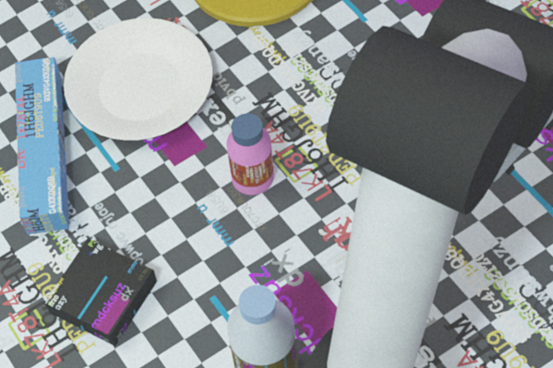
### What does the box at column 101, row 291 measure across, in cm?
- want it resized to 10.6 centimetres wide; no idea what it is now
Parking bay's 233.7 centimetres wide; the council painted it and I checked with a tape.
8.3

